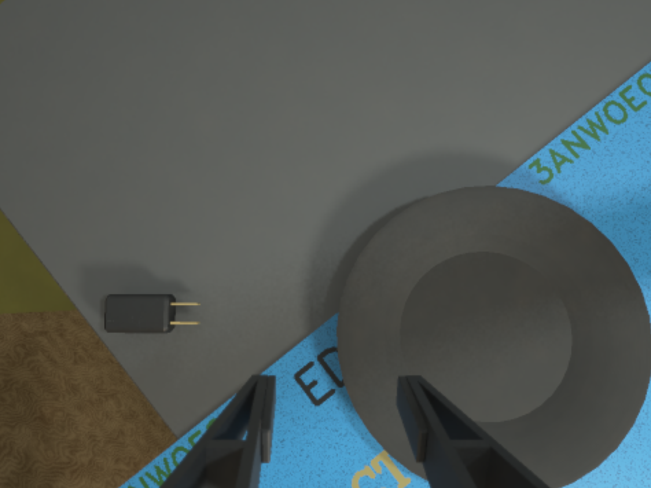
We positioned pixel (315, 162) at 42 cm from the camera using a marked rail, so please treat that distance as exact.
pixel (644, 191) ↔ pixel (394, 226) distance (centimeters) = 22.8
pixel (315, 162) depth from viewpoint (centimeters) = 42
